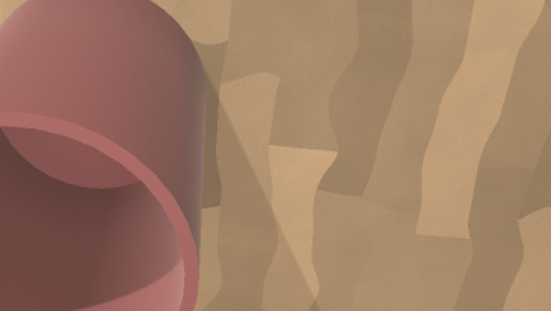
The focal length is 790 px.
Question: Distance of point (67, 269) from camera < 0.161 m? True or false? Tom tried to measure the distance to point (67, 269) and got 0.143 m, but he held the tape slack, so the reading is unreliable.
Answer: False

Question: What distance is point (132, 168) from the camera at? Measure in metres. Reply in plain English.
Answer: Close to 0.151 m.

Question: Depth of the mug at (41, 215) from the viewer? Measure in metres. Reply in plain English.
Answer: Depth: 0.242 m.

